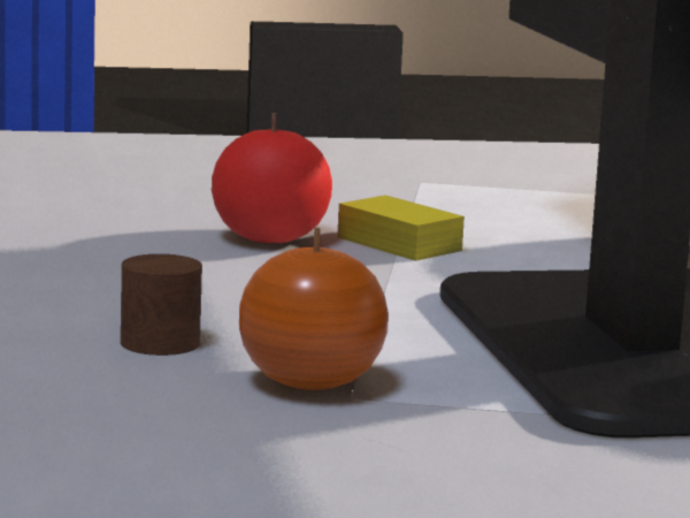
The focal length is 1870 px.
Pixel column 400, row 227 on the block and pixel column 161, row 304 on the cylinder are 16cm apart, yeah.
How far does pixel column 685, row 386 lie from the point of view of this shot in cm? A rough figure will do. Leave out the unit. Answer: 57
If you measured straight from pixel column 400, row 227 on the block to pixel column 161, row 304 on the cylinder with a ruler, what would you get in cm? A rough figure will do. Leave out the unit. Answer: 16
